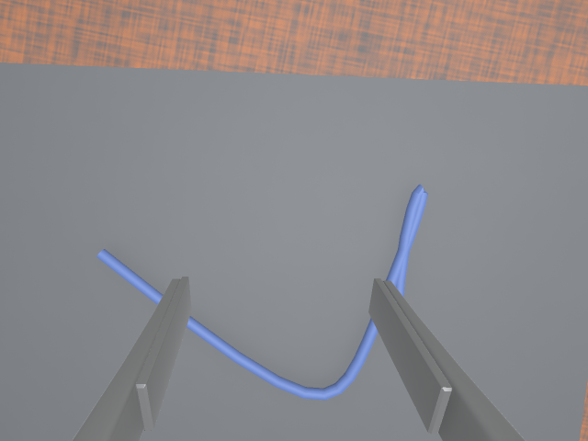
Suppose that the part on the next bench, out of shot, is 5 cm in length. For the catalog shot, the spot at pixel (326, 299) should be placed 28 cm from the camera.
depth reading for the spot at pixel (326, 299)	21 cm
